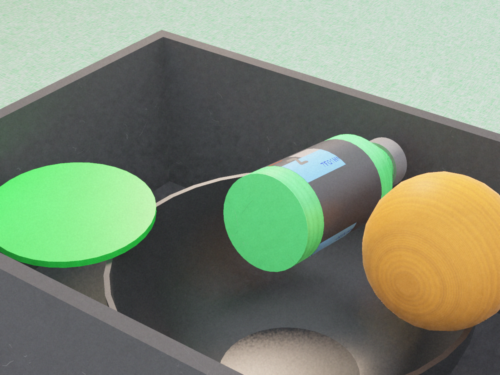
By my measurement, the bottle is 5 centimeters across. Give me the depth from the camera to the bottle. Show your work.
True size ~ 5.0 cm (given)
Edge pixels: (295, 153), (338, 239)
Size in the image = sqrt((338 - 295)**2 + (239 - 153)**2) = 96 px
Focal length ~ 1010 px
Distance from the camera = focal length * true size / size in the image = 1010 * 5.0 / 96 = 52.6 cm
